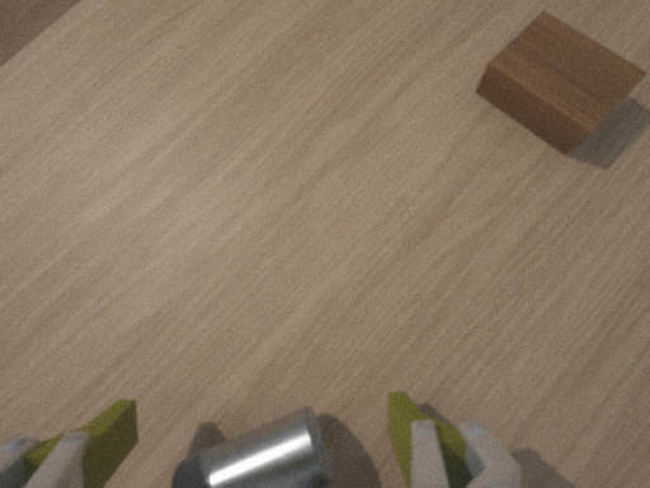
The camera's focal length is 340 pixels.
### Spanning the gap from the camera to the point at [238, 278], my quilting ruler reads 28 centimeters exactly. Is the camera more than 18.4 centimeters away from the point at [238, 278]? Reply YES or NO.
YES

